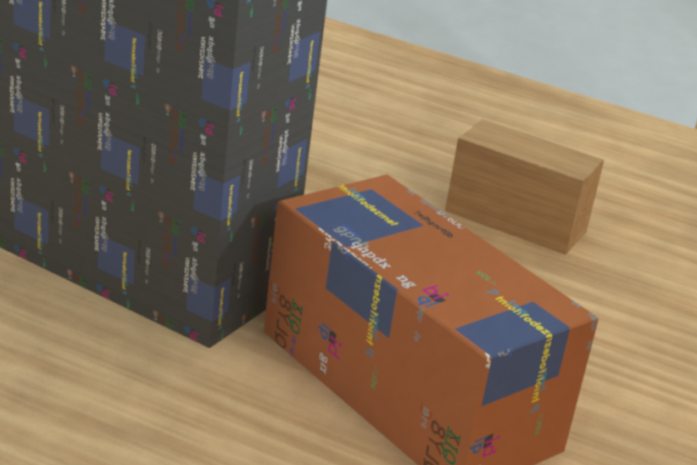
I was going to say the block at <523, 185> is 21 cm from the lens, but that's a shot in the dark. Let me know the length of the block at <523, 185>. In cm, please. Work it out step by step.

Distance from the camera ~ 73.9 cm
Edge pixels: (453, 163), (591, 209)
Span in the image = sqrt((591 - 453)**2 + (209 - 163)**2) = 145 px
Focal length ~ 1380 px
True span = distance from the camera * span in the image / focal length = 73.9 * 145 / 1380 = 7.8 cm
